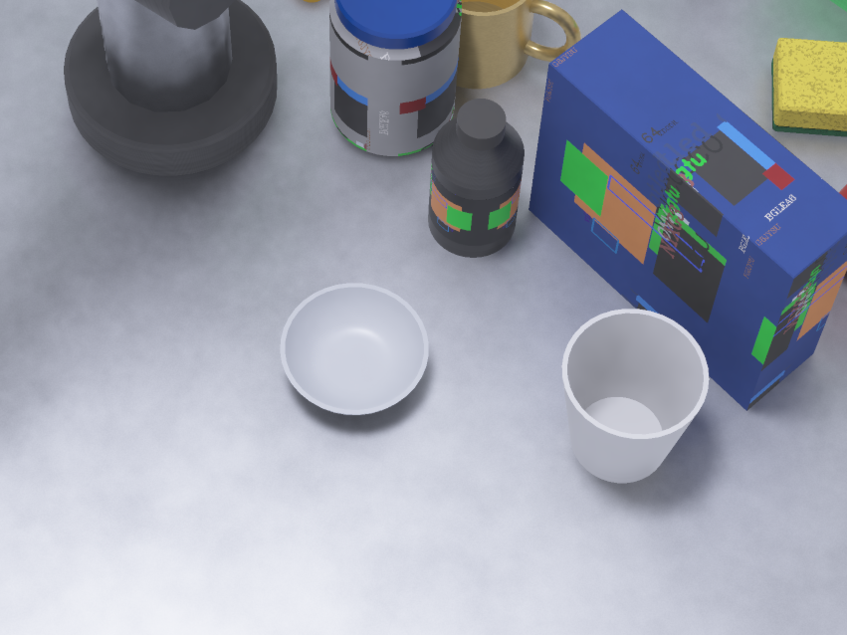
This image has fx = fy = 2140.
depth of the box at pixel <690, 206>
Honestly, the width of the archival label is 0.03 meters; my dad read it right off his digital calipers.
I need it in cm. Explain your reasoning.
Real size ≈ 22.9 cm
Edges: (547, 74), (822, 328)
Size in pixels = √((822 - 547)² + (328 - 74)²) = 374 px
Depth = focal length × real size / size in pixels = 2140 × 22.9 / 374 = 131.0 cm
